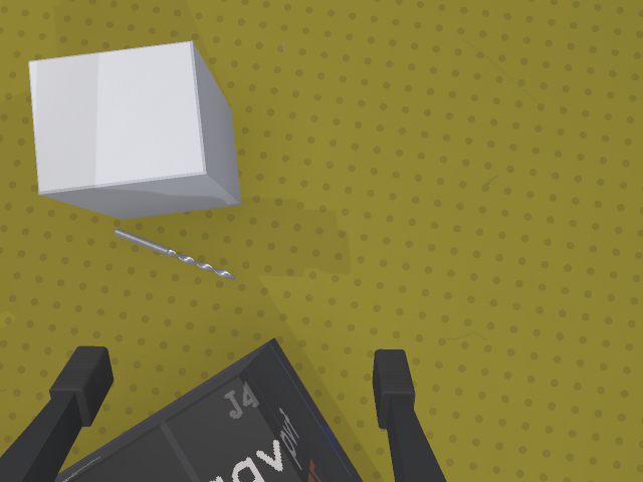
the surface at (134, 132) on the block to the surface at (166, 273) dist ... 8.6 cm.
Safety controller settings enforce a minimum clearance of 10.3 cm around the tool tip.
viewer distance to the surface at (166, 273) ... 24.2 cm.
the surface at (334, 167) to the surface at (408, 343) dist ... 8.9 cm.
